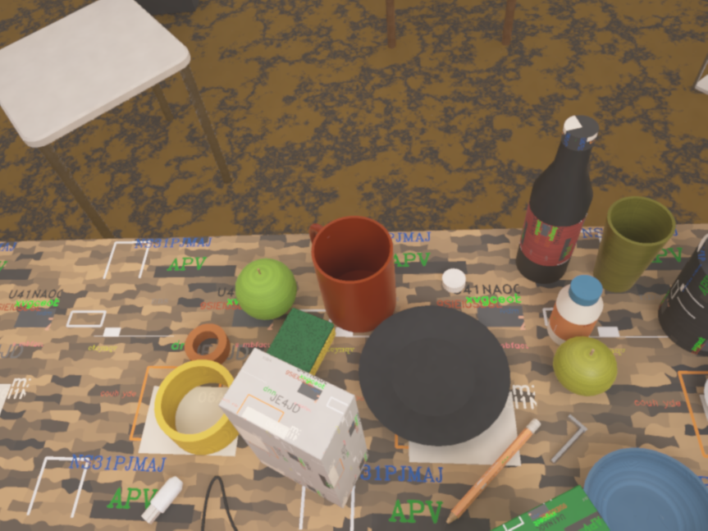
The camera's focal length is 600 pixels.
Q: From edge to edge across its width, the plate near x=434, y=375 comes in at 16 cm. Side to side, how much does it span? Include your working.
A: True size = 16.0 cm (given)
No estimate is needed, so the answer is 16.0 cm.
